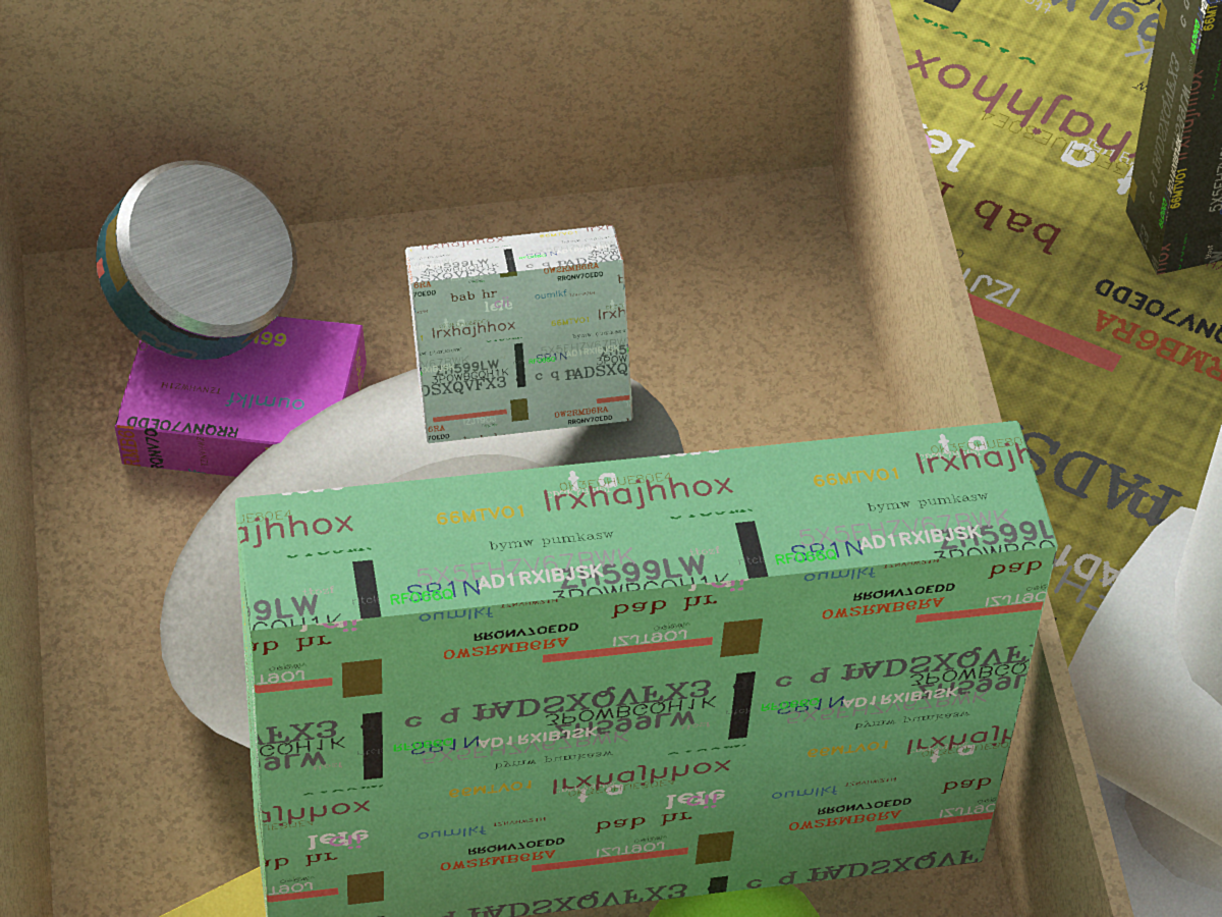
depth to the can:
1.5 m.
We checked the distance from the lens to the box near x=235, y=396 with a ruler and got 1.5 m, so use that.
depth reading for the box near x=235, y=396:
1.5 m.
